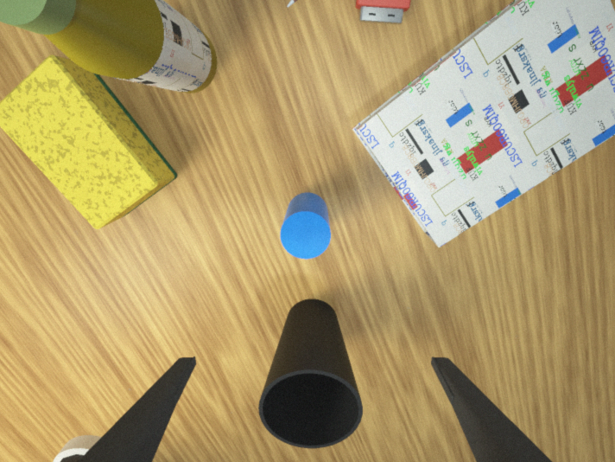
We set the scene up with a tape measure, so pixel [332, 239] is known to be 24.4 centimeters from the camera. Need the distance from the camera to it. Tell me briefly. Pixel [332, 239] is at a depth of 24.4 centimeters.
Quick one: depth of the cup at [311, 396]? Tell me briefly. Relative to the camera, the cup at [311, 396] sits at a depth of 22.5 centimeters.
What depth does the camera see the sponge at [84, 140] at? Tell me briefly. The distance from the camera to the sponge at [84, 140] is 19.1 centimeters.
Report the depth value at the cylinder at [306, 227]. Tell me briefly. The depth of the cylinder at [306, 227] is 18.7 centimeters.
